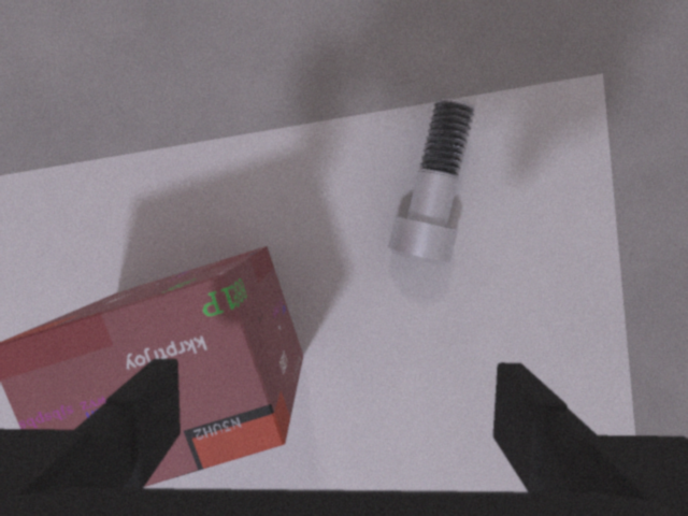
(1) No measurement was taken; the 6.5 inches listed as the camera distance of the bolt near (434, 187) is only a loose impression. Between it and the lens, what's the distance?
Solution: 8.3 inches
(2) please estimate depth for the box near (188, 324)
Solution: 5.9 inches
